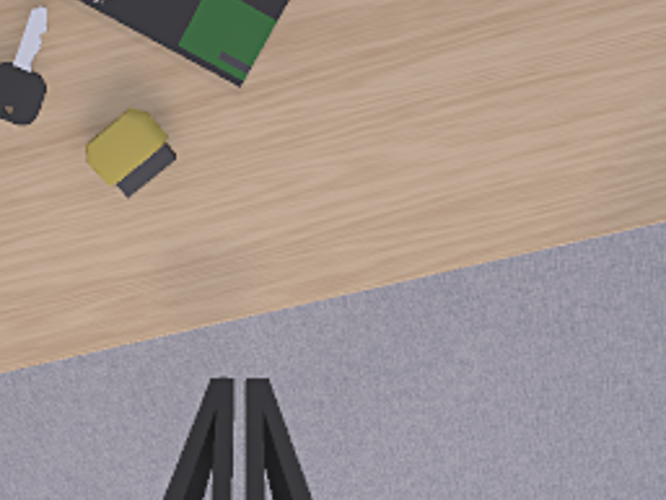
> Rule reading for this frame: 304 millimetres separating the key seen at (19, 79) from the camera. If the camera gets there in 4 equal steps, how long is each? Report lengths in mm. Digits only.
76
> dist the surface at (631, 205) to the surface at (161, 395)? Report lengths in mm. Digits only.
977
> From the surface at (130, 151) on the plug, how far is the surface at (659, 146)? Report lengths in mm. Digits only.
210
